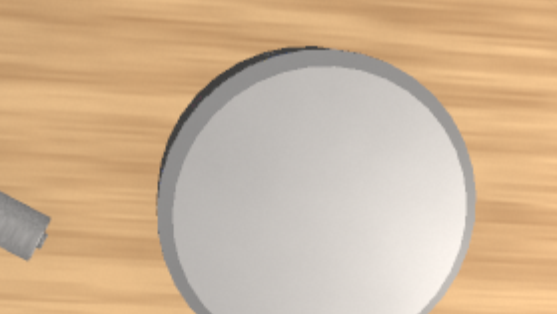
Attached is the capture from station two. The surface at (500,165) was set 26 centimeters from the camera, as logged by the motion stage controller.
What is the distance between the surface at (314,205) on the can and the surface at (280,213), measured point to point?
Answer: 0.9 centimeters
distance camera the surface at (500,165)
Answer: Depth: 26 centimeters.
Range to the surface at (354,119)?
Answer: 21.6 centimeters.
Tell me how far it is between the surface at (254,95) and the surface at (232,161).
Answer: It comes to 1.7 centimeters.
